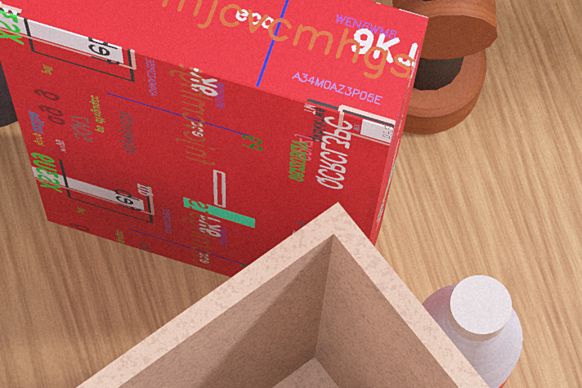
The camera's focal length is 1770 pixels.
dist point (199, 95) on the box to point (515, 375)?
about 32.1 cm
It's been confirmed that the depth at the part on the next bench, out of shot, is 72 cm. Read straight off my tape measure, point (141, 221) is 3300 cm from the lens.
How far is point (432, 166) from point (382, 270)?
about 26.6 cm
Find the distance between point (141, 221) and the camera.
It looks closer to 100.9 cm, so I'd double-check that 3300 cm.
